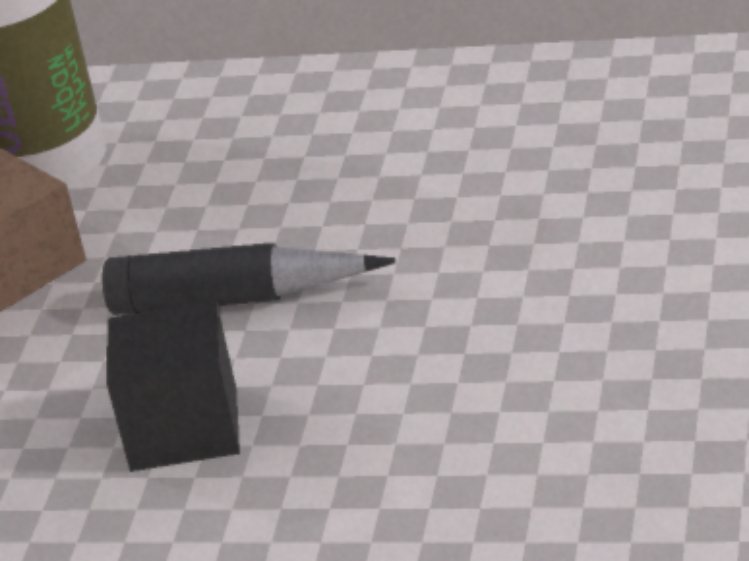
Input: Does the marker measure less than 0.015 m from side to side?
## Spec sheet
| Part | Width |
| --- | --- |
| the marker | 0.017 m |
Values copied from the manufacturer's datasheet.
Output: no
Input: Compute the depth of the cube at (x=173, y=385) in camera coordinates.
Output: 0.686 m
